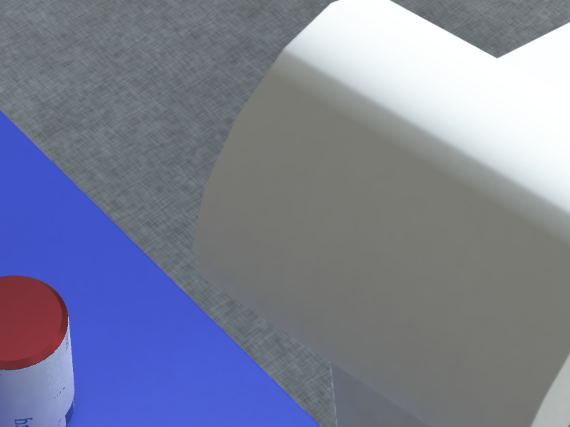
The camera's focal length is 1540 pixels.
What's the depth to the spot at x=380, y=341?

39 centimetres

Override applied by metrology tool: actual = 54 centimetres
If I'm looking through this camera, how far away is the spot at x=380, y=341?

54 centimetres

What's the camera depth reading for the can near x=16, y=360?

134.7 centimetres

